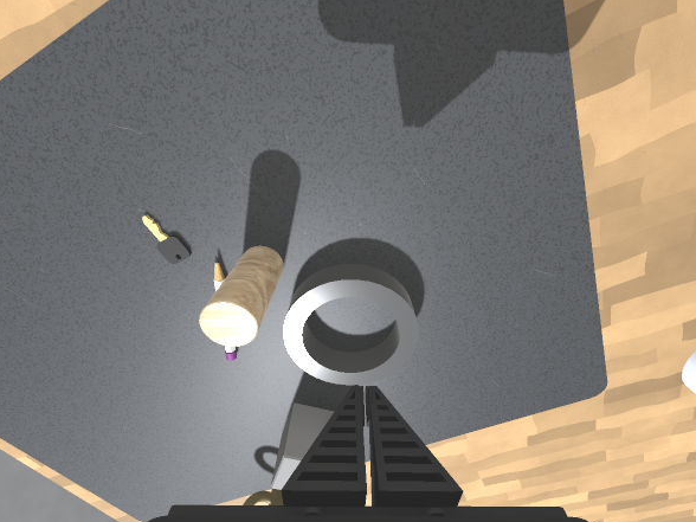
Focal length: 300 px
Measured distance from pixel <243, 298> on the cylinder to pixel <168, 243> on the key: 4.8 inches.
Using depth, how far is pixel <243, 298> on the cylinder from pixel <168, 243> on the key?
4.8 inches.
